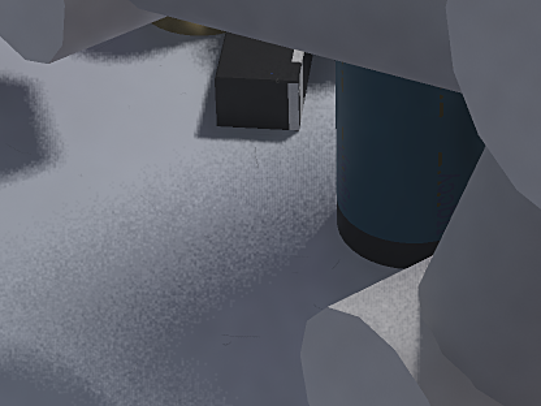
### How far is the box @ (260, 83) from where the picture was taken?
The camera is 42.3 inches from the box @ (260, 83).

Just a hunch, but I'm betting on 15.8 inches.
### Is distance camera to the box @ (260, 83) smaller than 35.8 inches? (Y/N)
N

